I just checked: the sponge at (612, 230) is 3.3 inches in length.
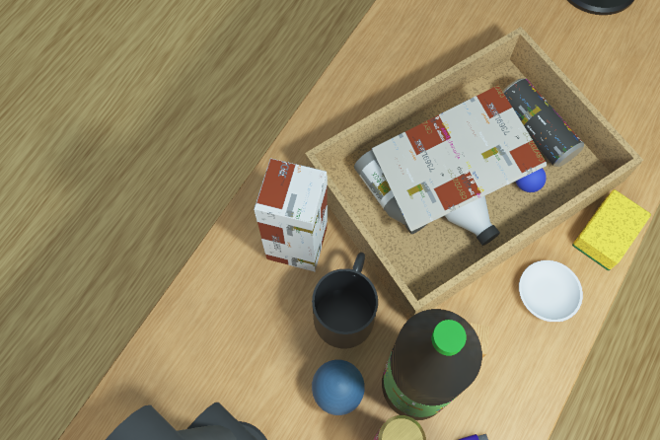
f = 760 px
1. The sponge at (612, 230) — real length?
3.3 inches
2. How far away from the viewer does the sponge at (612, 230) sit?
34.2 inches
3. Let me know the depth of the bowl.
34.3 inches
